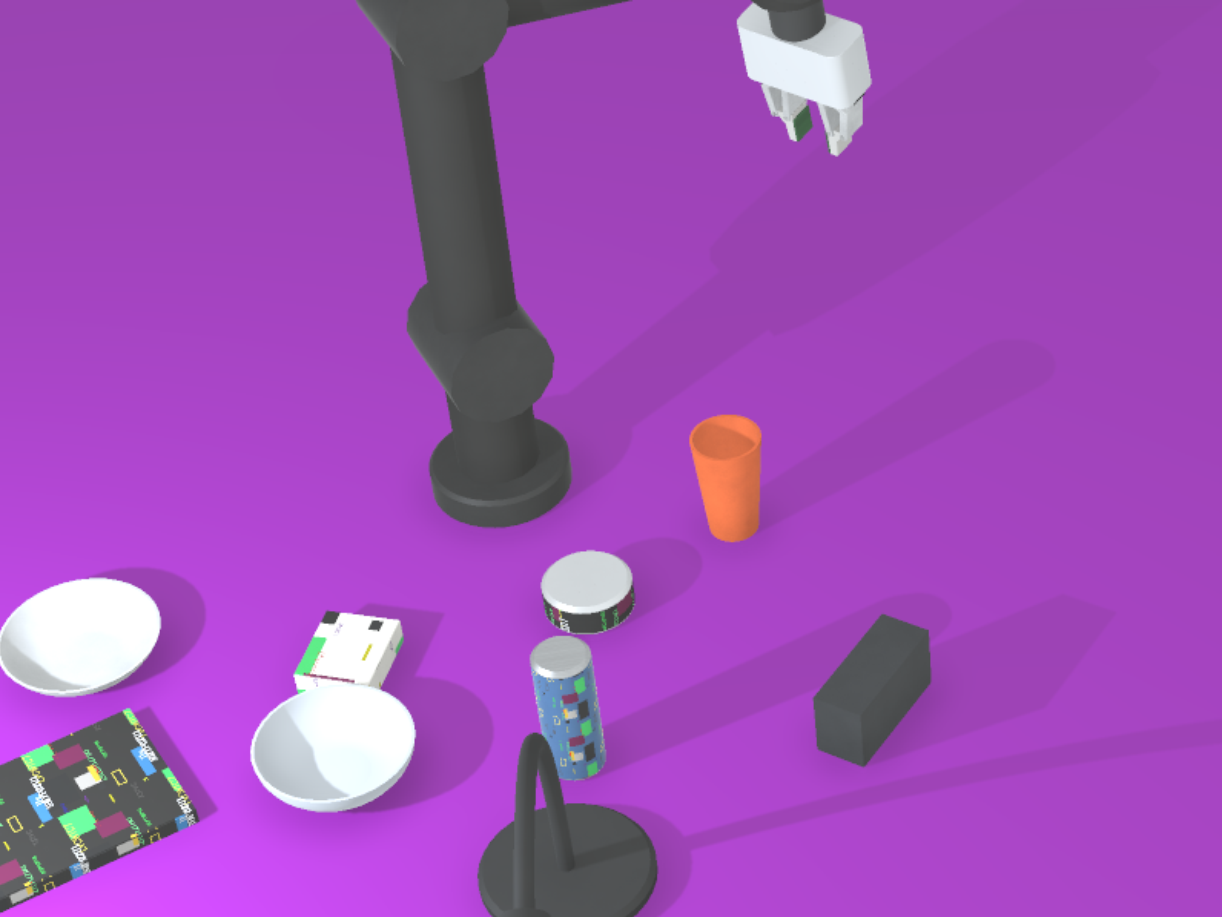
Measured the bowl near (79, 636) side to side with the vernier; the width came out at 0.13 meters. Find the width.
Measured across, the bowl near (79, 636) comes to 0.13 meters.
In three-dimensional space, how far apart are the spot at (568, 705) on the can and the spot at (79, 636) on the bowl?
The Euclidean distance from the spot at (568, 705) on the can to the spot at (79, 636) on the bowl measures 0.46 meters.
